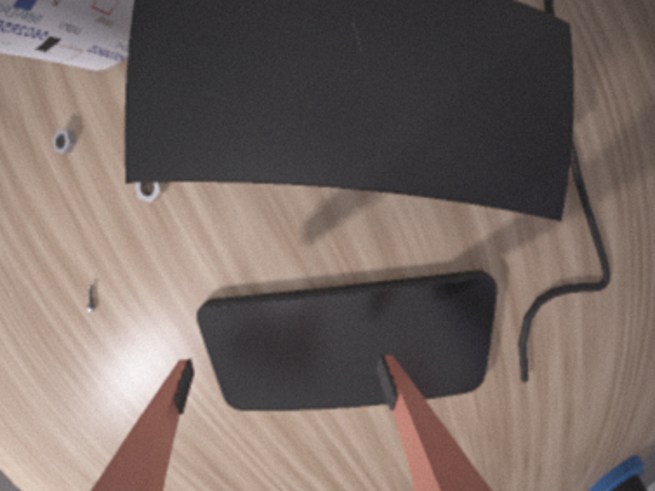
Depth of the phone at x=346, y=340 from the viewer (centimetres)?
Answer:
14.9
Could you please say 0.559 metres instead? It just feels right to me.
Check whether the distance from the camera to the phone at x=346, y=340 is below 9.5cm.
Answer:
No
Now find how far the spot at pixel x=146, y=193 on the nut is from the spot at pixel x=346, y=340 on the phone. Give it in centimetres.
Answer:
12
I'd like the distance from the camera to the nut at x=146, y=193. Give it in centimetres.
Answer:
13.7
